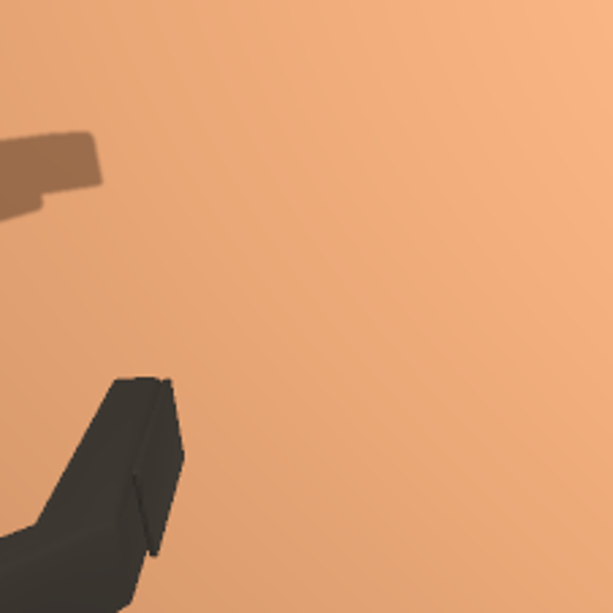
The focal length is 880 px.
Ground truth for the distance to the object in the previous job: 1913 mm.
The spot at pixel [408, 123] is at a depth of 224 mm.
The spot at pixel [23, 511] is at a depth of 307 mm.
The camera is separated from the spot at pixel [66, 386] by 278 mm.
